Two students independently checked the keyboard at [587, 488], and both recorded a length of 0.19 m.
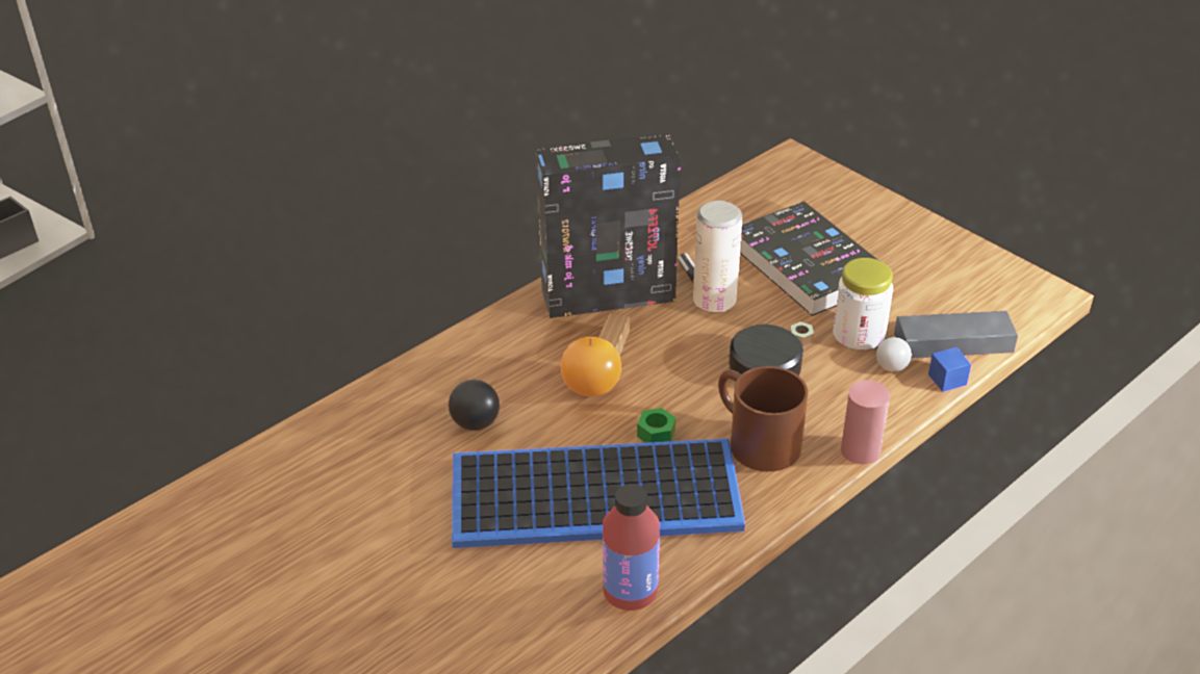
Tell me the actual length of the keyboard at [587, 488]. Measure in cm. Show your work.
Actual size ≈ 19.0 cm (from the question)
No estimate is needed, so the answer is 19.0 cm.
